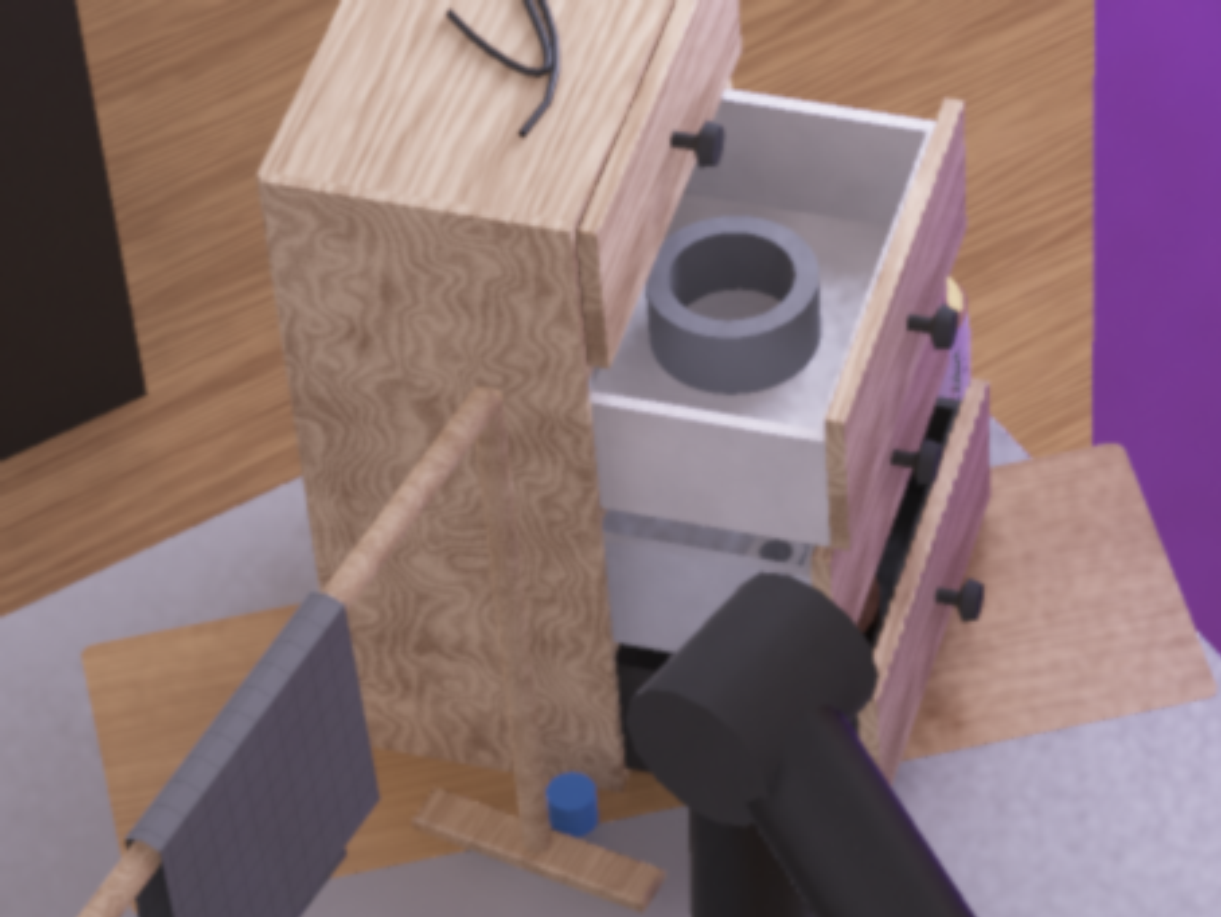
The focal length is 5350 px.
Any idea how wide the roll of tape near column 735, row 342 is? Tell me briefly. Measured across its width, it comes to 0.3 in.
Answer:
Roughly 0.3 feet. The 0.3 in figure must have the wrong number or unit.
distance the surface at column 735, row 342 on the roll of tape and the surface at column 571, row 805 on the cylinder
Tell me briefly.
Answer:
The distance is about 1 foot.
